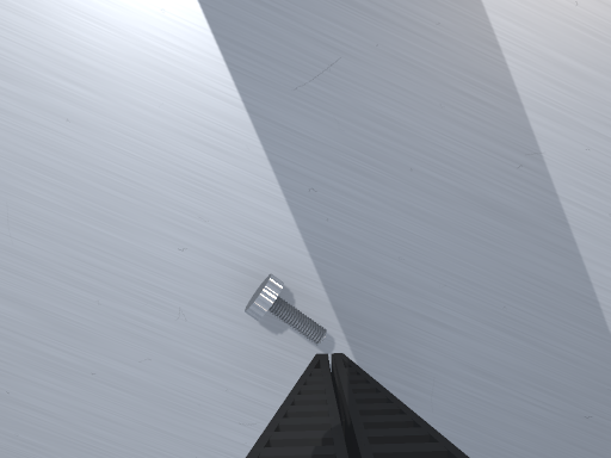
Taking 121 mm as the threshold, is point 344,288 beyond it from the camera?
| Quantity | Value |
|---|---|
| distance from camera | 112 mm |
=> no
